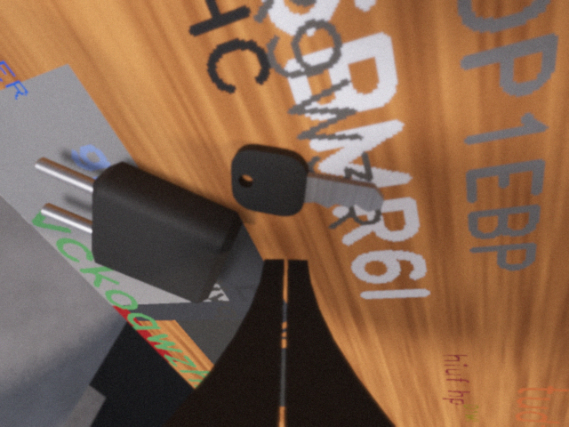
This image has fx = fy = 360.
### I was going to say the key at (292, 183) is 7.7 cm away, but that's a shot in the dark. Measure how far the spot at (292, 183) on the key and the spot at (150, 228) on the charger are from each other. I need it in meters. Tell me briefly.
Close to 0.04 m.

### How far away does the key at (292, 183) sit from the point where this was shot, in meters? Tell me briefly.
It's about 0.091 m away.

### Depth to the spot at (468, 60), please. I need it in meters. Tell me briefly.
The depth is 0.068 m.

